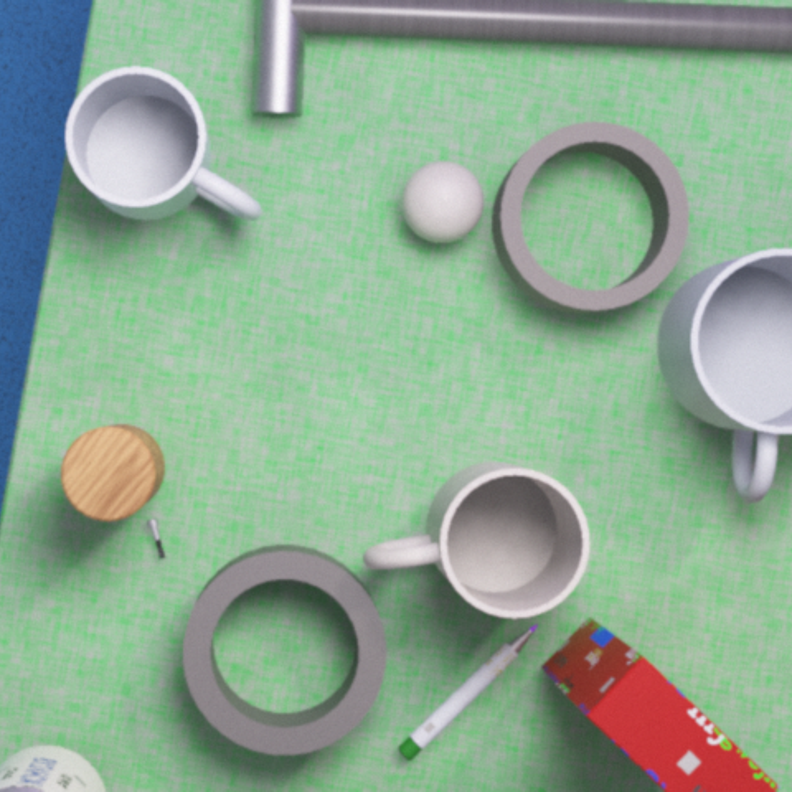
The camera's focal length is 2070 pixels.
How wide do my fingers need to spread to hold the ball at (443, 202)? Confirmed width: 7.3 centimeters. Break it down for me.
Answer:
True span ≈ 7.3 cm (from the question)
So the width is 7.3 cm.
